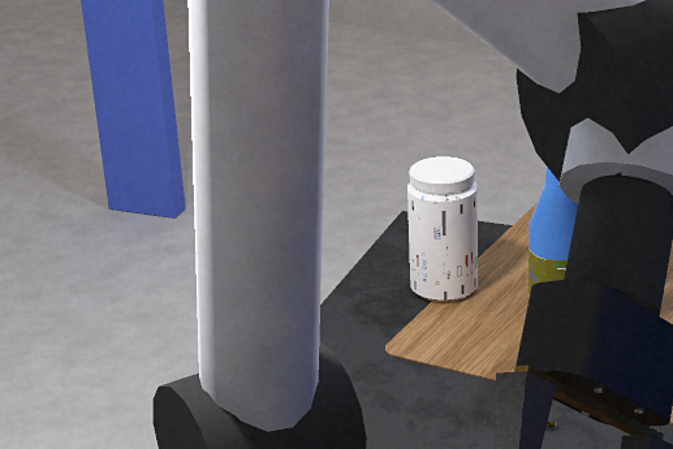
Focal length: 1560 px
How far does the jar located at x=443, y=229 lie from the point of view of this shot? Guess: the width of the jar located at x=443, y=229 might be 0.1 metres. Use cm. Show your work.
Actual size ≈ 6.9 cm
Edge pixels: (409, 229), (477, 229)
Size in the image = 477 − 409 = 68 px
Depth = focal length × actual size ÷ size in the image = 1560 × 6.9 ÷ 68 = 158.3 cm
